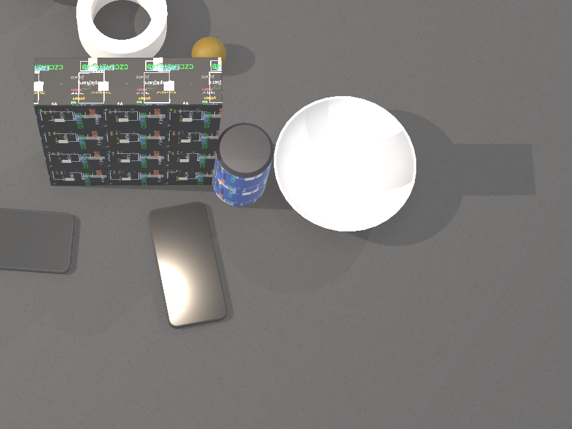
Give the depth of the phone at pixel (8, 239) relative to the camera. around 173 cm
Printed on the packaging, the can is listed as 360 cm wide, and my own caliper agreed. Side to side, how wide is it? About 6 cm, going by the photo. Is 360 cm a typo?
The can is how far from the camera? around 164 cm
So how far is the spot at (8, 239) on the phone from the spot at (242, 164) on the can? around 30 cm
